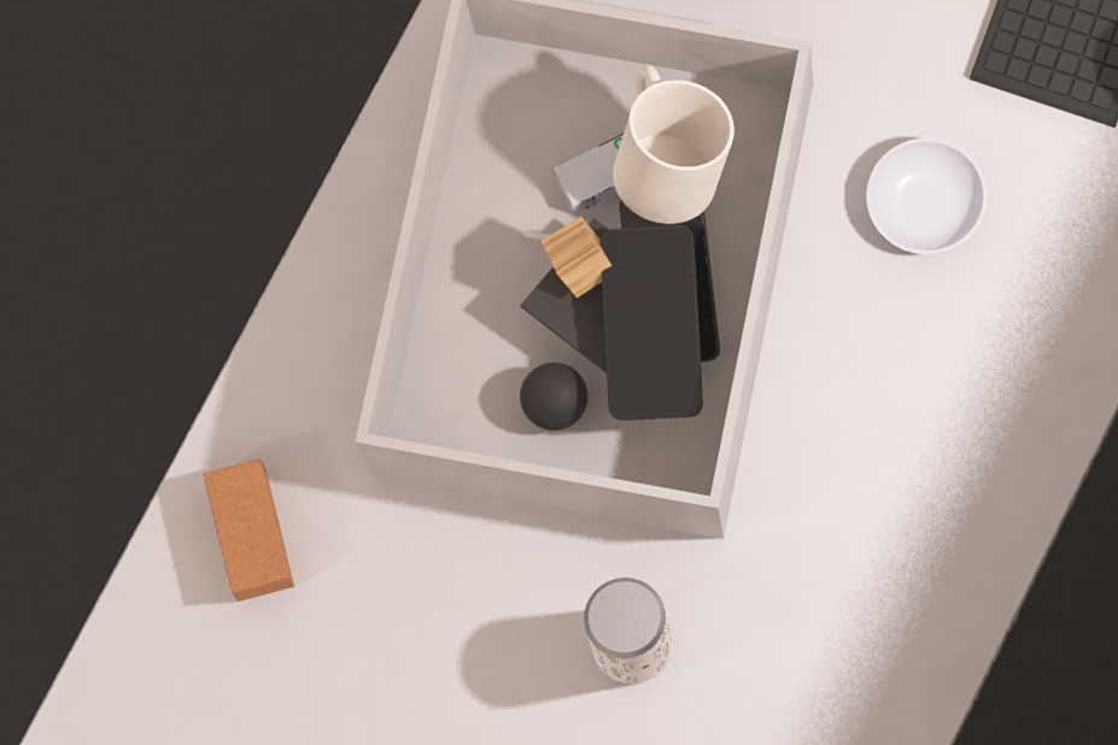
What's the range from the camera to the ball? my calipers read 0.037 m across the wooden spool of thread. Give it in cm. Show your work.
Physical size: about 5.6 cm
Endpoints: (520, 396), (587, 396)
Apparent size = 587 - 520 = 67 px
Focal length: about 4870 px
Distance from the camera = focal length * physical size / apparent size = 4870 * 5.6 / 67 = 407.0 cm
